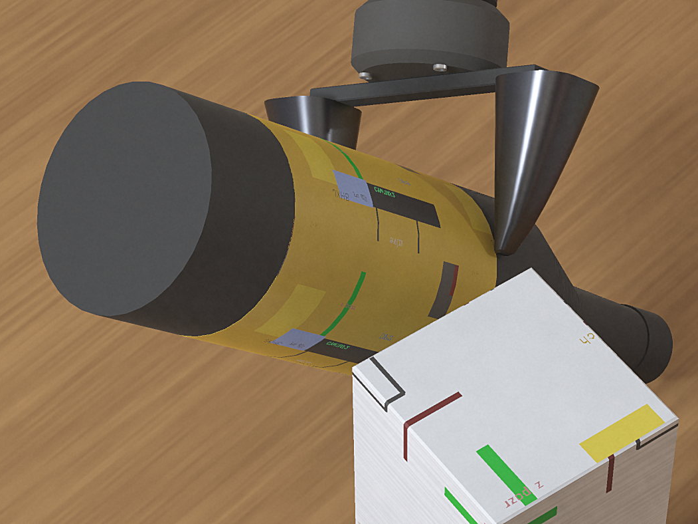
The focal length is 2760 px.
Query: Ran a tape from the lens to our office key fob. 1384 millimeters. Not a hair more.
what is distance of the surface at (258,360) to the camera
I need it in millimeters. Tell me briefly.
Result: It's 1129 millimeters away.
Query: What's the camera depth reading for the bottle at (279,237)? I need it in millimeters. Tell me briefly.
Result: Looks like 877 millimeters.
